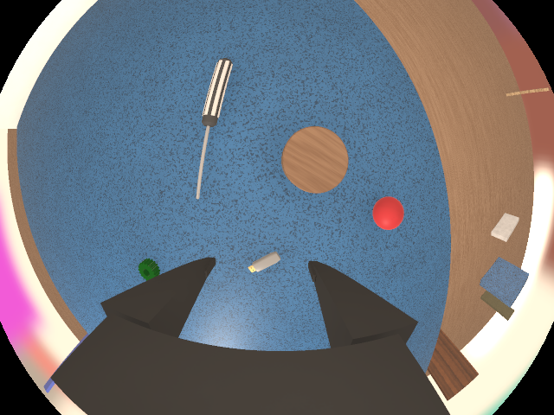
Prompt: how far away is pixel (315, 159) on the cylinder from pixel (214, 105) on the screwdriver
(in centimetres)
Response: 11

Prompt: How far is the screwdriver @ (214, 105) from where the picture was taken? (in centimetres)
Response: 15.4

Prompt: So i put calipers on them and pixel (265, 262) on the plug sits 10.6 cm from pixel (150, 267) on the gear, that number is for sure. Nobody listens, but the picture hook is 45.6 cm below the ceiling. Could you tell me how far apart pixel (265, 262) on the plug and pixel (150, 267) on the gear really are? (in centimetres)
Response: 10.6

